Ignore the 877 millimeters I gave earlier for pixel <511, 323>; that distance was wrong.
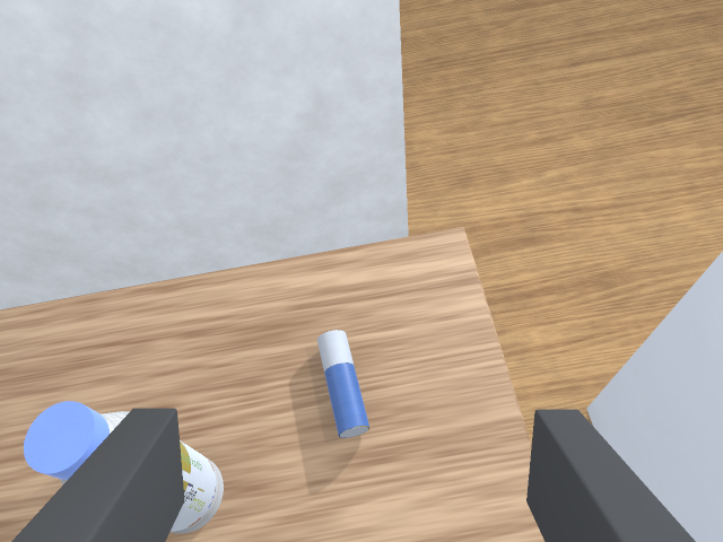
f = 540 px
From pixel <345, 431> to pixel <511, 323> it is 862 millimeters.
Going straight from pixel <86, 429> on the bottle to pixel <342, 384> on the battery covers 166 millimeters.
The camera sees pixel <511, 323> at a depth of 1142 millimeters.
